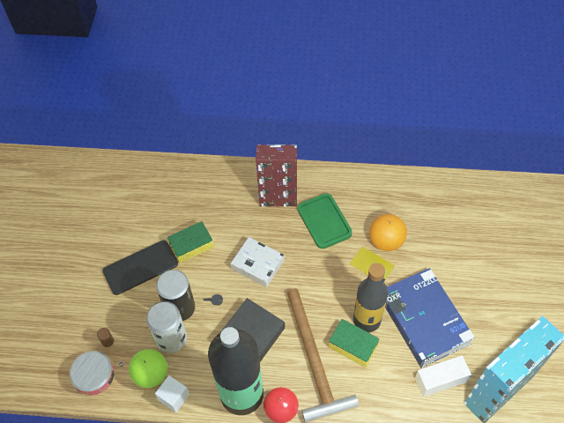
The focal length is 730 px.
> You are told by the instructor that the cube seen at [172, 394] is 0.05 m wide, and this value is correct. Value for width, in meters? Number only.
0.05
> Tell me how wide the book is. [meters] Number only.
0.12
